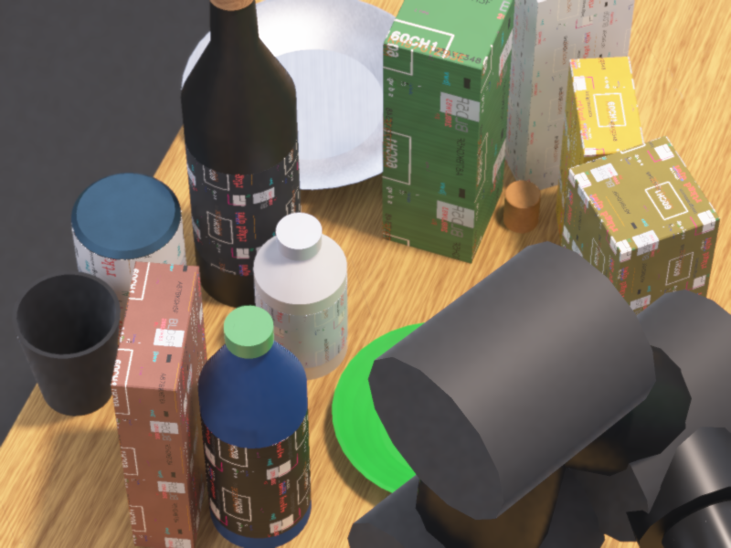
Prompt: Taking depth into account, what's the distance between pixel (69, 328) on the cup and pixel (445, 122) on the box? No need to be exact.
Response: I get 1 foot.

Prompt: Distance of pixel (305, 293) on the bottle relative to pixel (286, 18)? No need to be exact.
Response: That's roughly 1 foot.

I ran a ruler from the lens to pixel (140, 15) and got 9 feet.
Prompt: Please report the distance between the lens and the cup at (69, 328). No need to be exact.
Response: 6 feet.

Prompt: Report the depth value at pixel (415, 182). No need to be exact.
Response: The camera is 6 feet from pixel (415, 182).

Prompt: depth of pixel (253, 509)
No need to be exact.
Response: The camera is 5 feet from pixel (253, 509).

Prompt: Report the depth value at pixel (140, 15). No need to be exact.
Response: 9 feet, going by the figure you gave.

